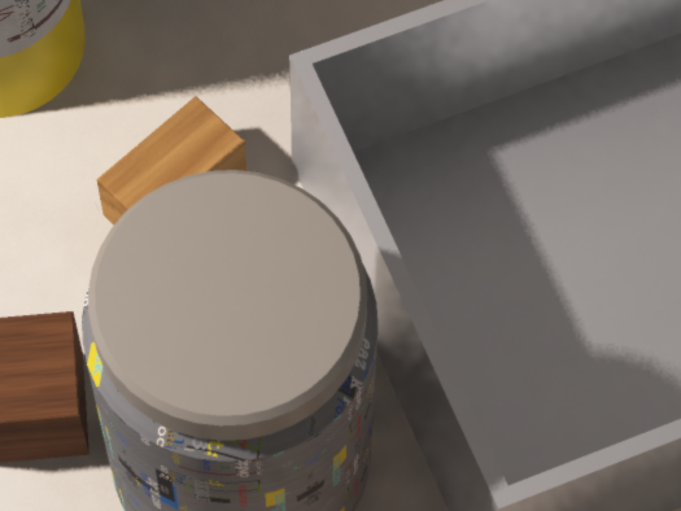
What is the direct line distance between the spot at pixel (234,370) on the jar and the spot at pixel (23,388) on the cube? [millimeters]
120 millimeters

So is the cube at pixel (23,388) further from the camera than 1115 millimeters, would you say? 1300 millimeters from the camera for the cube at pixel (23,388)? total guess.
nope

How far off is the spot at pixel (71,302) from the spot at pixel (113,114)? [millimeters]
70 millimeters

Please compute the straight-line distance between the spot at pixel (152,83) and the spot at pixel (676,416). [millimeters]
208 millimeters

